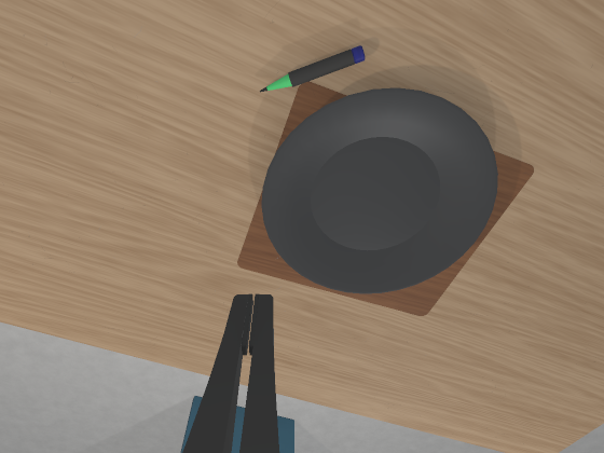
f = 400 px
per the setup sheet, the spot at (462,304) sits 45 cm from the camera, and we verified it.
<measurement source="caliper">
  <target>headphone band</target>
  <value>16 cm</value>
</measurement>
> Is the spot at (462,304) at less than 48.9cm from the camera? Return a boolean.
true
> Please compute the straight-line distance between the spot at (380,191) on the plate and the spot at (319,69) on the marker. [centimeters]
12.2cm
